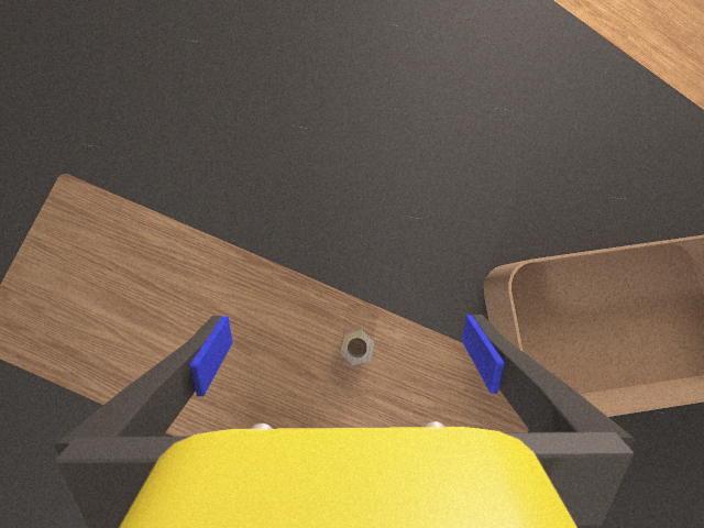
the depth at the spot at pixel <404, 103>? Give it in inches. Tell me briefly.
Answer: The depth is 15.2 inches.
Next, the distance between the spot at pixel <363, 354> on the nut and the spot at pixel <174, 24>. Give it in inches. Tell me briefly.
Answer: My estimate is 17.5 inches.
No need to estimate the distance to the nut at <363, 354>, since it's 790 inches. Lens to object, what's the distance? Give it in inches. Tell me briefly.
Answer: It looks closer to 13.6 inches, so I'd double-check that 790 inches.
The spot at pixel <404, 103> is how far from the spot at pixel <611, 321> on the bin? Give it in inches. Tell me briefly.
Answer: That's roughly 13.3 inches.
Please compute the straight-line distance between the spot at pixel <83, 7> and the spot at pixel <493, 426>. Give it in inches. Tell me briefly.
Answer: Looks like 26.6 inches.
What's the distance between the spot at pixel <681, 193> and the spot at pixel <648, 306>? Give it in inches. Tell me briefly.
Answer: That's roughly 5.5 inches.
